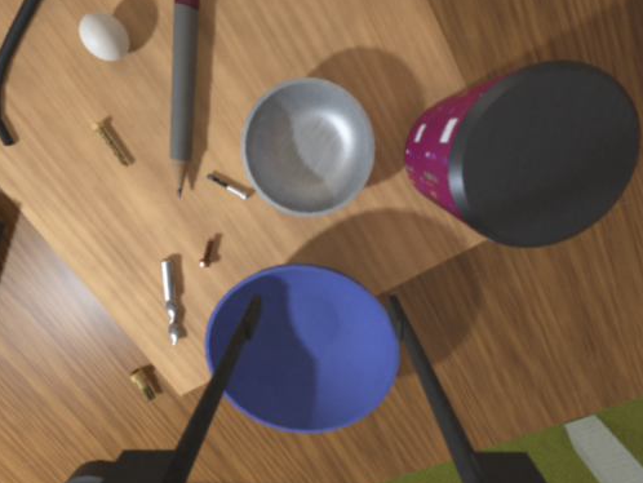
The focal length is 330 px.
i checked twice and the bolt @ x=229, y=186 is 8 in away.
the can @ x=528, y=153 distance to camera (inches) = 4
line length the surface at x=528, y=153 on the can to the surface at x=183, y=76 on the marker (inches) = 7
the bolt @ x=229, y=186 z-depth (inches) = 8
